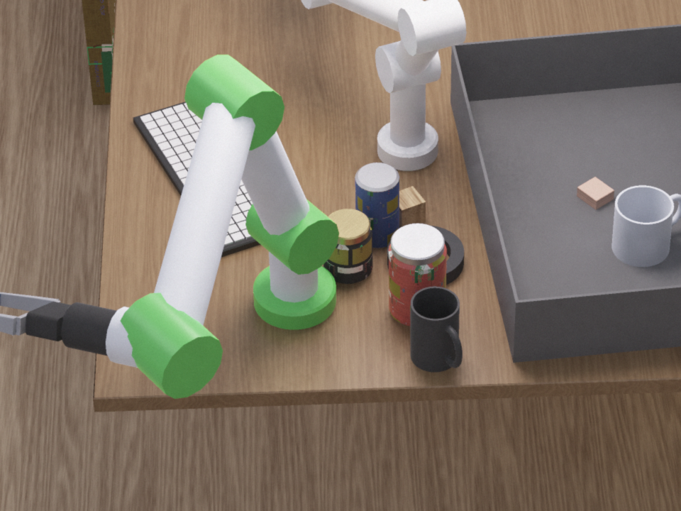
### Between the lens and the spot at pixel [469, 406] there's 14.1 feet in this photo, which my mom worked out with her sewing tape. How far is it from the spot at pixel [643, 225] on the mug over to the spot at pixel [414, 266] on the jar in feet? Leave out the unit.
1.2

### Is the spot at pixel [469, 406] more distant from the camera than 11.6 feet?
Yes.

